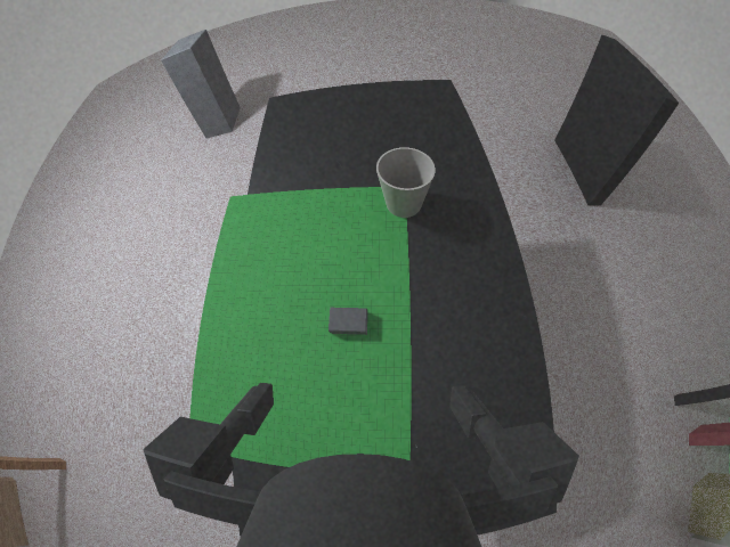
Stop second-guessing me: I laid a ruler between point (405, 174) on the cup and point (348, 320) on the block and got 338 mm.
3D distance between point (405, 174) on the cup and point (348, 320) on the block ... 338 mm
